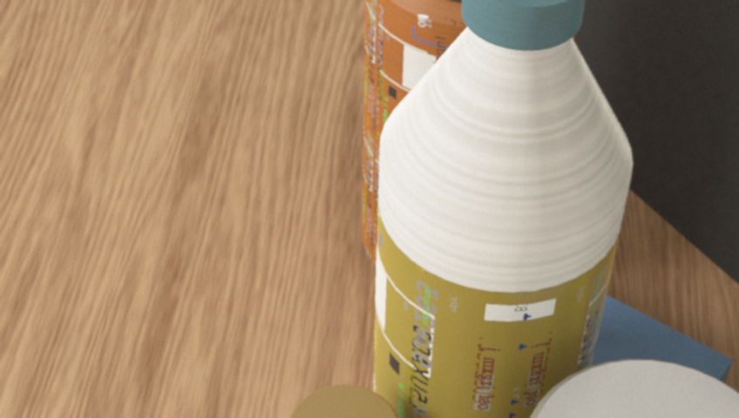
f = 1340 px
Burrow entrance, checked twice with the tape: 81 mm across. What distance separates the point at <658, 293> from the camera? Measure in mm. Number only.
510
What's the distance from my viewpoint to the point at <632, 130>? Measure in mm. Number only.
532
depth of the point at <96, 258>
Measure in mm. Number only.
519
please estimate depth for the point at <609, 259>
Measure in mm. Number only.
370
